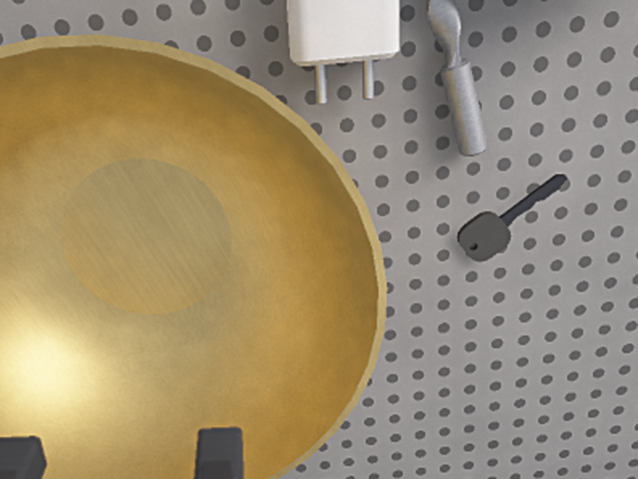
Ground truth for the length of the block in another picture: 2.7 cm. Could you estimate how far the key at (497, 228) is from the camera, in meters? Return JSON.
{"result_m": 0.298}
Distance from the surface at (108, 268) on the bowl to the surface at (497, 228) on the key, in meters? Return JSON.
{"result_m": 0.181}
